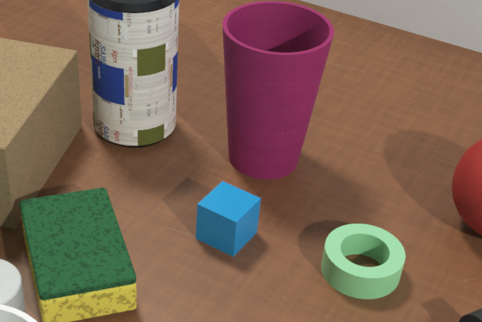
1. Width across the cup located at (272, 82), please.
6.6 cm or so.
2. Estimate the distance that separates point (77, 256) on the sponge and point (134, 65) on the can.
It comes to 16.1 cm.
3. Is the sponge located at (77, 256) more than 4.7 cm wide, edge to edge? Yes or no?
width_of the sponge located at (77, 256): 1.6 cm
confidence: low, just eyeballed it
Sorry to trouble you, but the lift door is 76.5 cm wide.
yes
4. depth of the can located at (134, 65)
About 60.4 cm.
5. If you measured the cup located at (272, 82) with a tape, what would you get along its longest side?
Probably 12.8 cm.
